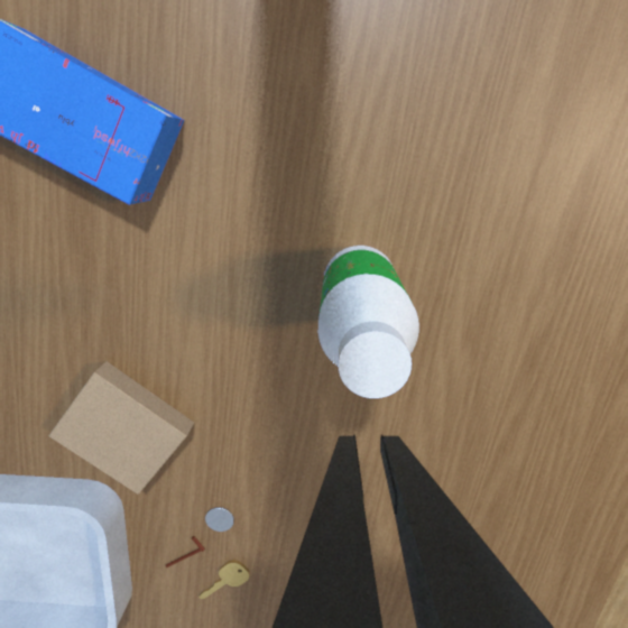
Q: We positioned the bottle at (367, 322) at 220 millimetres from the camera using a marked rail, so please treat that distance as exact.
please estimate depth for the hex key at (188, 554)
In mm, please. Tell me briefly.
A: 442 millimetres.
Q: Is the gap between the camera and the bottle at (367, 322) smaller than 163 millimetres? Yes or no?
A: no
